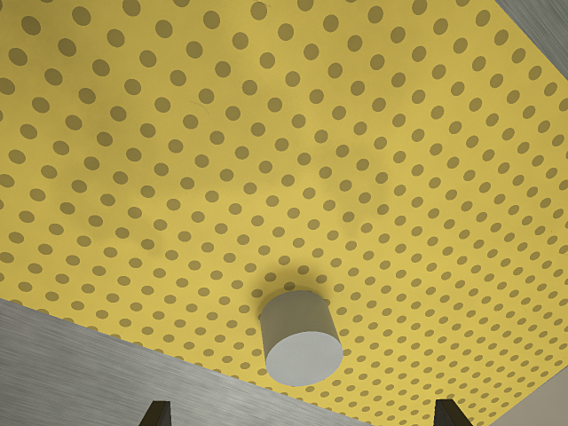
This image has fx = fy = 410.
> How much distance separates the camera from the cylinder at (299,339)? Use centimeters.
22.6cm
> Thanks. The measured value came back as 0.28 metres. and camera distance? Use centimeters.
28cm
